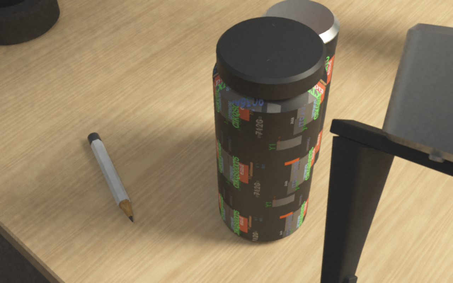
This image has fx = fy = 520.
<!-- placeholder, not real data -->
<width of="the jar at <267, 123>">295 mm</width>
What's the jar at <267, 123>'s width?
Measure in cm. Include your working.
Depth ≈ 31.9 cm
Endpoints: (214, 129), (319, 129)
Apparent size = 319 - 214 = 105 px
Real size = depth · apparent size / focal length = 31.9 · 105 / 520 = 6.4 cm
